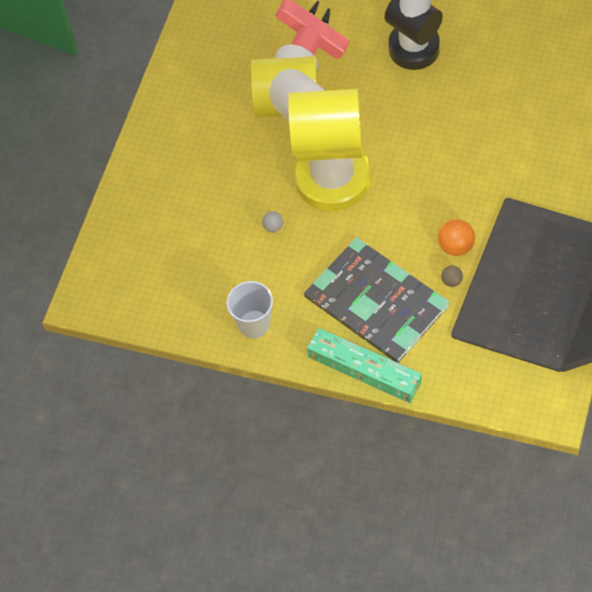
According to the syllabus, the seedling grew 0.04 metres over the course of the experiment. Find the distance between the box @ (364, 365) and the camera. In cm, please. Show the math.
Physical span ≈ 21.2 cm
Edge pixels: (311, 341), (417, 389)
Apparent span = √((417 - 311)² + (389 - 341)²) = 116 px
Focal length ≈ 1770 px
Distance = focal length · physical span / apparent span = 1770 · 21.2 / 116 = 323.5 cm
